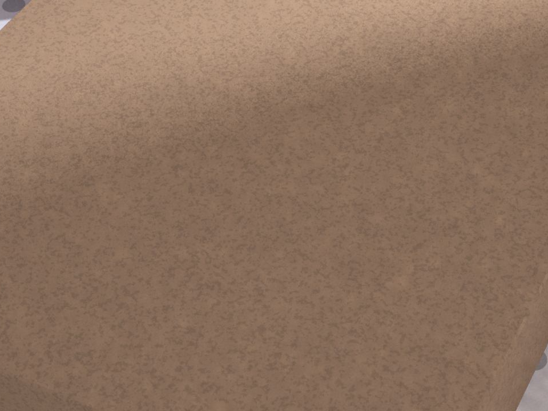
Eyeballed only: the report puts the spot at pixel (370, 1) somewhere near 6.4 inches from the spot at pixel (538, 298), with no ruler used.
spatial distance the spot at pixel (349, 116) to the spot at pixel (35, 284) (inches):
4.6
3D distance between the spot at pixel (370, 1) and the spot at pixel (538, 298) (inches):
5.6
